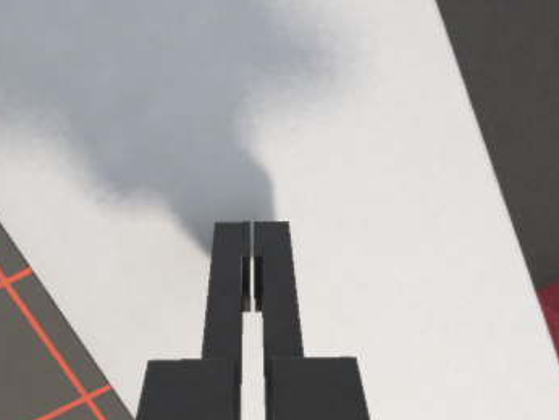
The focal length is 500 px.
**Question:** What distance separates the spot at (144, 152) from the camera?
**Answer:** 16.1 centimetres

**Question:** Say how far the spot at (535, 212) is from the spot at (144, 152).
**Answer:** 119 centimetres

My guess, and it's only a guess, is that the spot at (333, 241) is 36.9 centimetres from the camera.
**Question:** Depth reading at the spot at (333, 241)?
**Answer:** 18.1 centimetres

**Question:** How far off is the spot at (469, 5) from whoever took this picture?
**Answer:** 100.1 centimetres

